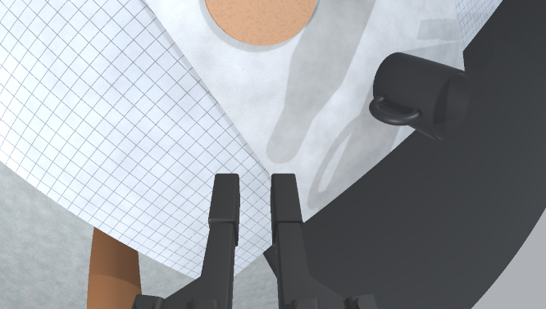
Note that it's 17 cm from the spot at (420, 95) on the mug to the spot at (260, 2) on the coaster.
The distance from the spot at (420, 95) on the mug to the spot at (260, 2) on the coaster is 17 cm.
